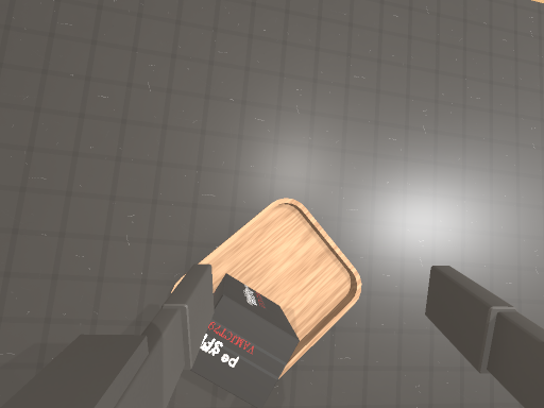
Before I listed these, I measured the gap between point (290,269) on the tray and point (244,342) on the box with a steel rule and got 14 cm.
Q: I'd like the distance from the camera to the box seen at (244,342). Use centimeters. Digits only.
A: 23.8
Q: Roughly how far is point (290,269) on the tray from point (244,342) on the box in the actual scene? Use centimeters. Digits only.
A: 14
